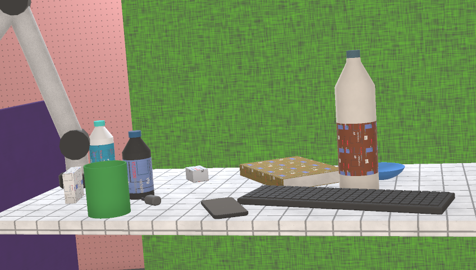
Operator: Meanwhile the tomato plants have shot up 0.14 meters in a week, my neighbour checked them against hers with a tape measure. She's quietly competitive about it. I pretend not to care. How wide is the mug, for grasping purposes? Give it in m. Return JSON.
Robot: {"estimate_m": 0.09}
